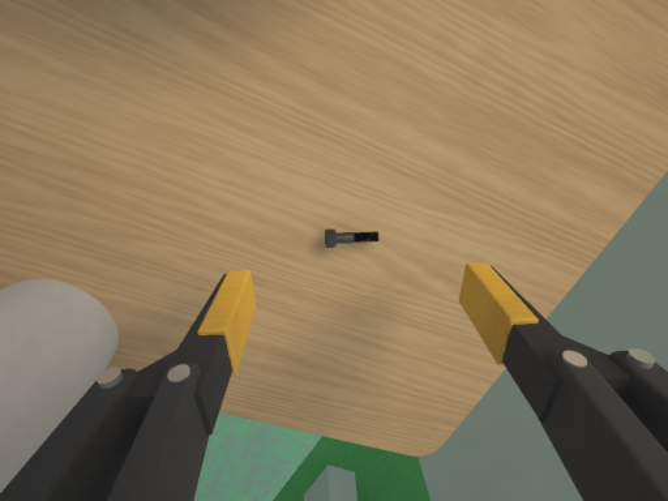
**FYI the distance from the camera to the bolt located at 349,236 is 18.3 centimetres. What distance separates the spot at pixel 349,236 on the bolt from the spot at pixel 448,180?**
Approx. 6.3 centimetres

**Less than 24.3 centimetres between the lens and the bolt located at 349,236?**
Yes

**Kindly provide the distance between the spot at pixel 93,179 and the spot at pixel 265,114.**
Approx. 9.7 centimetres

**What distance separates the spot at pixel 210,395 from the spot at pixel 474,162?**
Approx. 16.5 centimetres

